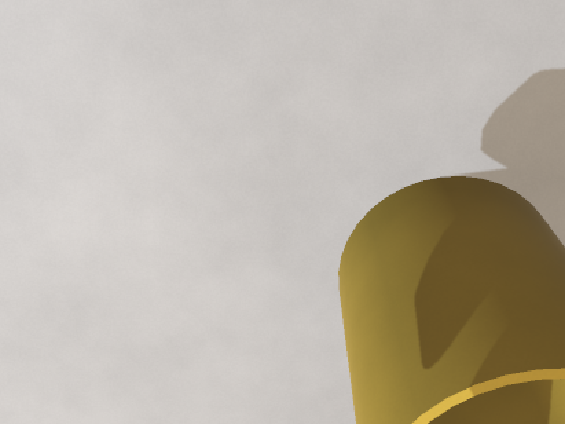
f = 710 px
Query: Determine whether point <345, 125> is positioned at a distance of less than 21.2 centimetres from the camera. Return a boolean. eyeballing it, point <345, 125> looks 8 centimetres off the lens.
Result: false
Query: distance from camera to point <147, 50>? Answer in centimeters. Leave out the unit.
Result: 24.7
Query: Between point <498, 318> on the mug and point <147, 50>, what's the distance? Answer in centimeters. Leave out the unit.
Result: 14.6
